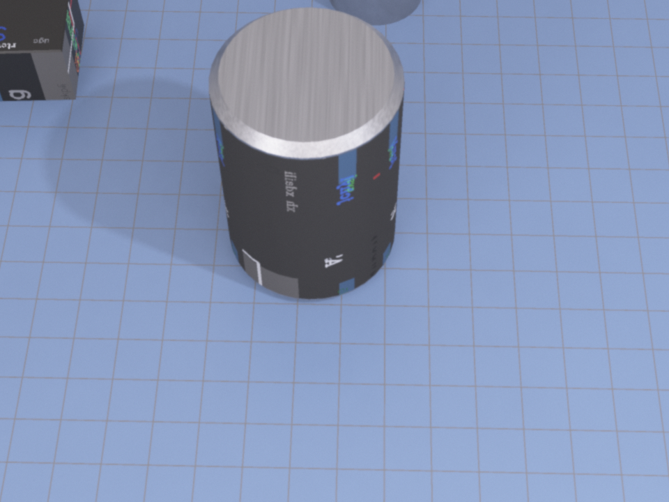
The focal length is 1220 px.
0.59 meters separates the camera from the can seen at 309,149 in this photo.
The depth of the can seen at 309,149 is 0.59 meters.
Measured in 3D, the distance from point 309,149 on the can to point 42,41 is 0.252 meters.
